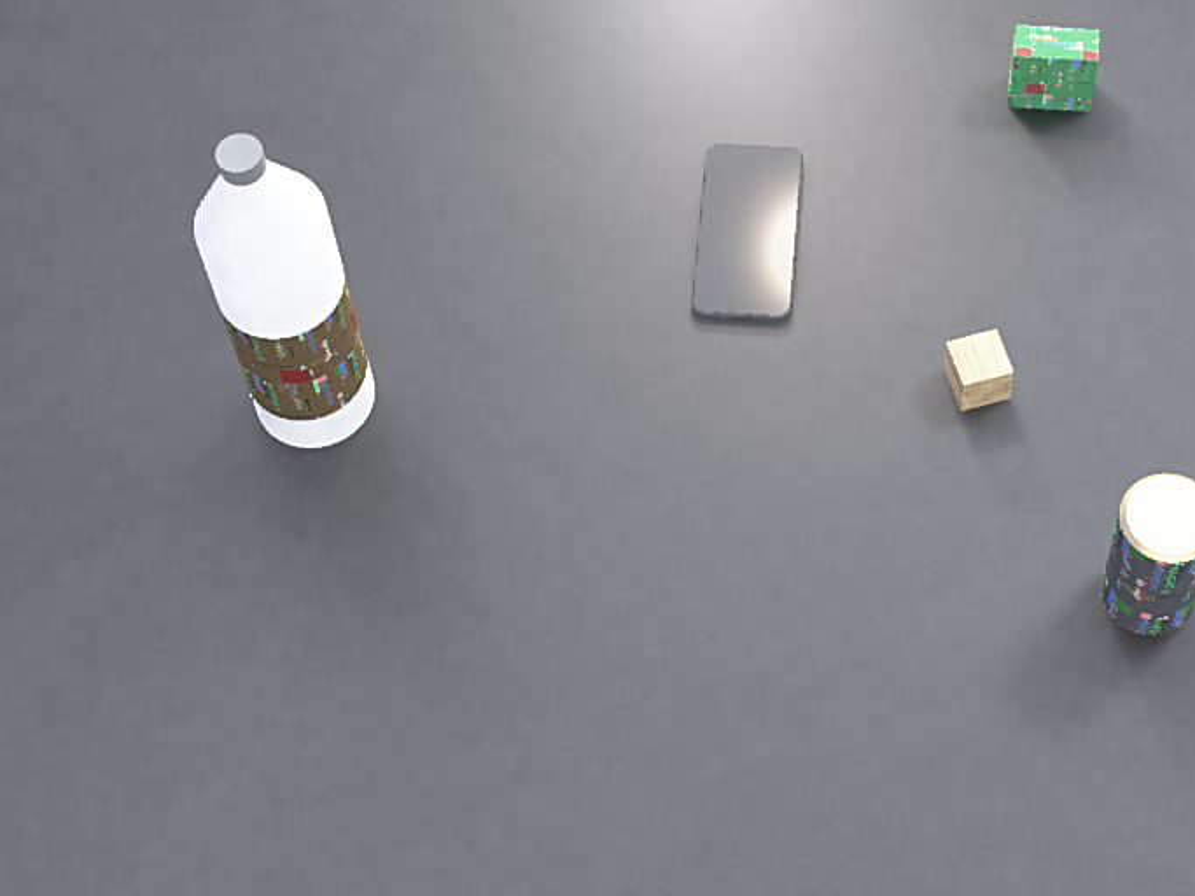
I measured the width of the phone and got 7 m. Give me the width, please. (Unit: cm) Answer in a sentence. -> Roughly 7 cm. The 7 m figure must have the wrong number or unit.
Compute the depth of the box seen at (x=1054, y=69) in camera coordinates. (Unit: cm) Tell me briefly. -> Somewhere near 198 cm.
